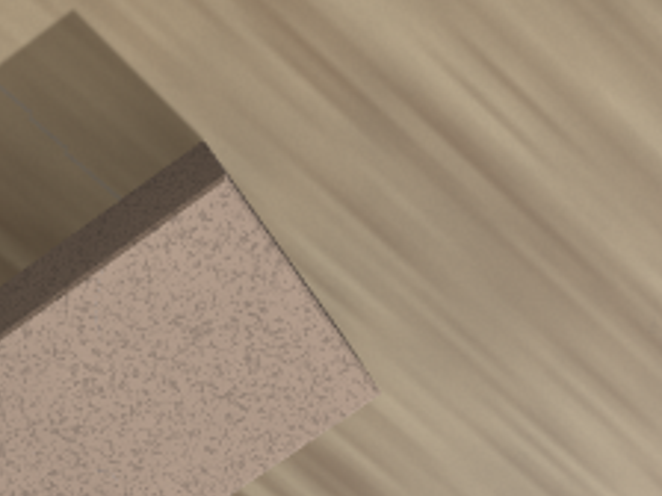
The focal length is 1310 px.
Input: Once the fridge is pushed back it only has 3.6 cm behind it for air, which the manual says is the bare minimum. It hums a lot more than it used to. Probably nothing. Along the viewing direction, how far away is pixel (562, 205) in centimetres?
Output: 26.7
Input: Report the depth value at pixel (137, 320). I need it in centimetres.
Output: 22.2
